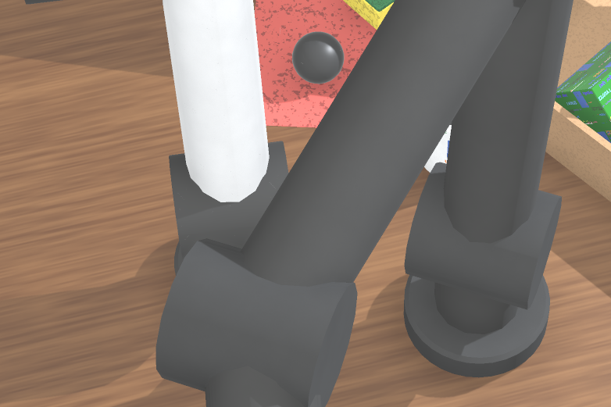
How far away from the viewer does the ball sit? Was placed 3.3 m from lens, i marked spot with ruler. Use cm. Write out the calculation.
Distance ≈ 330.0 cm (from the question)
So the depth is 330.0 cm.
